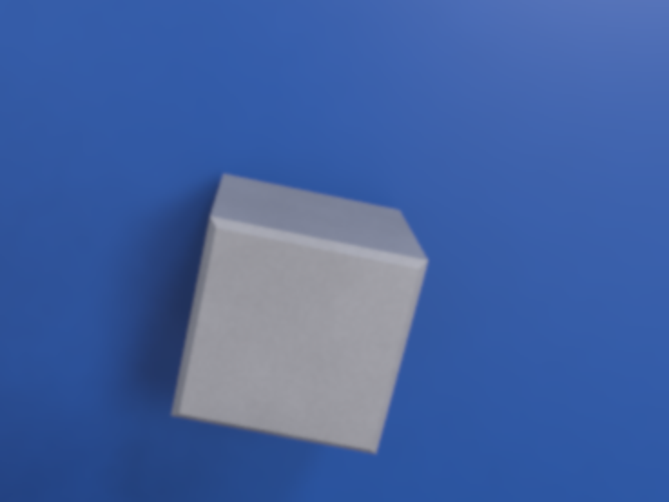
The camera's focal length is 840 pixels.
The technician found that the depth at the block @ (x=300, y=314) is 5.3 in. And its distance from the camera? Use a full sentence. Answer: The camera depth at the block @ (x=300, y=314) is 5.3 in.
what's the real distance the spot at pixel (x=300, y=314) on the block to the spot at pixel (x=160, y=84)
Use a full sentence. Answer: The segment joining the spot at pixel (x=300, y=314) on the block and the spot at pixel (x=160, y=84) has a length of 2.2 in.
